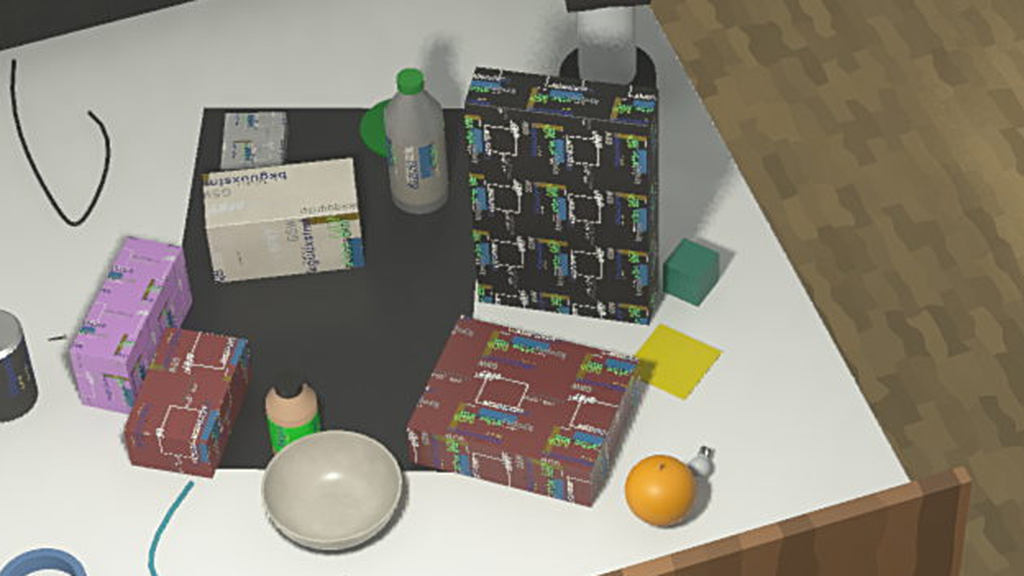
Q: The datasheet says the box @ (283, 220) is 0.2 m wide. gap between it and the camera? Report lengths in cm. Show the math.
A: Physical size: about 20.0 cm (as stated)
Opposite edges: (208, 228), (358, 212)
Size in pixels = sqrt((358 - 208)^2 + (228 - 212)^2) = 151 px
Focal length: about 2900 px
Depth = focal length * physical size / size in pixels = 2900 * 20.0 / 151 = 384.1 cm
